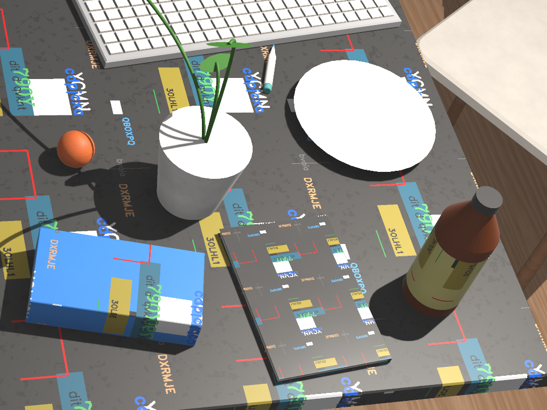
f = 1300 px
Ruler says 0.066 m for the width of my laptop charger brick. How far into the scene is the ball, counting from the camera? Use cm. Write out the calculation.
Physical size ≈ 4.2 cm
Opposite edges: (56, 148), (94, 148)
Size in the image = 94 − 56 = 38 px
Distance = focal length × physical size / size in the image = 1300 × 4.2 / 38 = 143.7 cm
